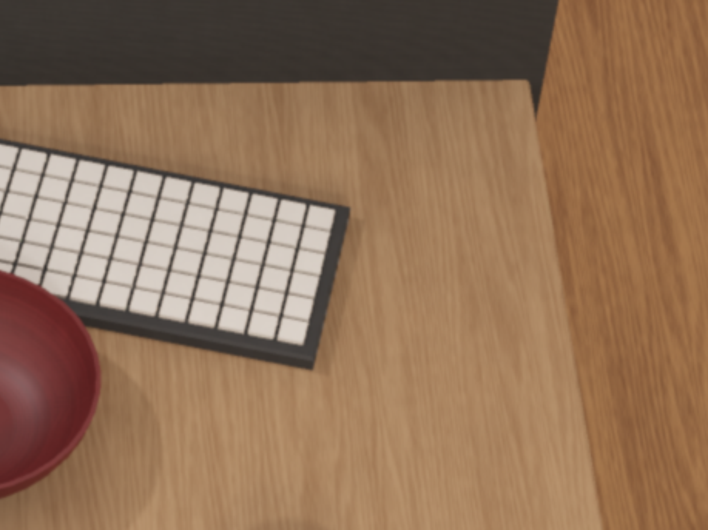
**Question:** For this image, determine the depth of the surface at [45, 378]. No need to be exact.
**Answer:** 2.3 metres.

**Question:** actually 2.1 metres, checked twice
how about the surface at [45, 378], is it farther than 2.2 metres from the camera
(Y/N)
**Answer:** N.

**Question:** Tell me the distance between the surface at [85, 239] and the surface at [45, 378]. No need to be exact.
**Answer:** 0.1 metres.

